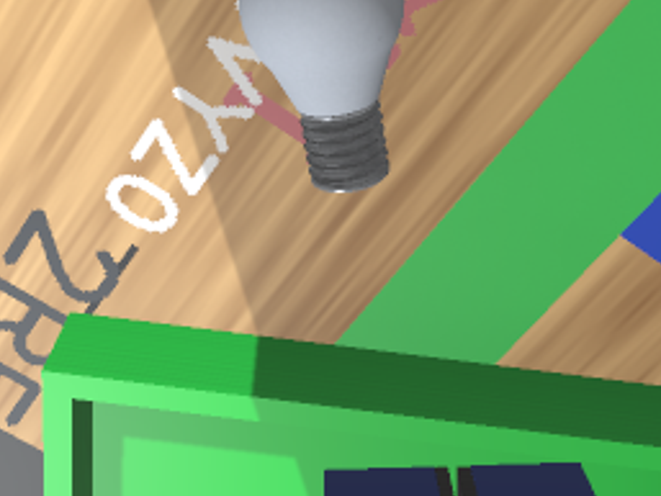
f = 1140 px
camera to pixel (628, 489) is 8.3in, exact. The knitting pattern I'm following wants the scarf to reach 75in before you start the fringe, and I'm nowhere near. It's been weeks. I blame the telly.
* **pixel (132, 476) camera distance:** 8.5in
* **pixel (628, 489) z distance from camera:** 8.3in
